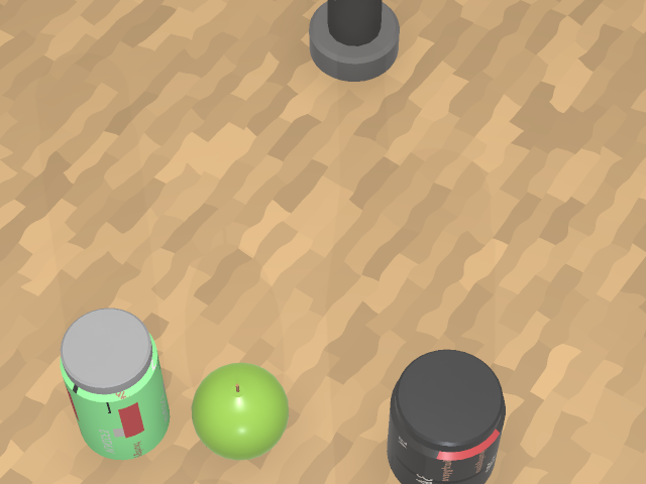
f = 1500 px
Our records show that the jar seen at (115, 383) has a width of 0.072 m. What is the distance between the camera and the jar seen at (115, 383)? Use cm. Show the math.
True size = 7.2 cm (as stated)
Endpoints: (69, 395), (161, 372)
Size in pixels = √((161 − 69)² + (395 − 372)²) = 95 px
Distance = focal length × true size / size in pixels = 1500 × 7.2 / 95 = 113.7 cm
